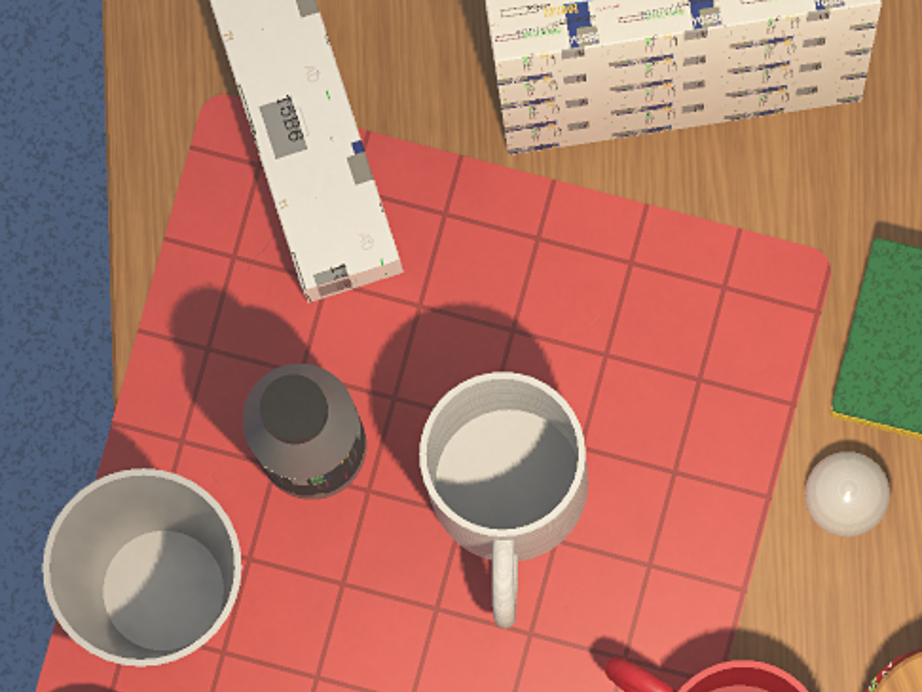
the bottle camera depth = 2.27 m
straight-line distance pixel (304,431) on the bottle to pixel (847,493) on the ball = 0.26 m
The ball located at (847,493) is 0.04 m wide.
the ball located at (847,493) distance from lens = 2.43 m
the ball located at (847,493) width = 0.04 m
